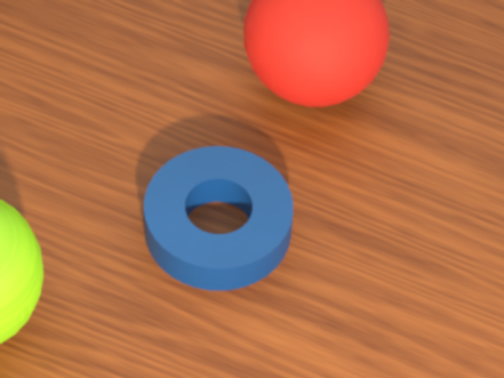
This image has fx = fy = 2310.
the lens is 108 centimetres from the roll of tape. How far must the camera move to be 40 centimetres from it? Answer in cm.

Going by the figure you gave, it's 68 centimetres.

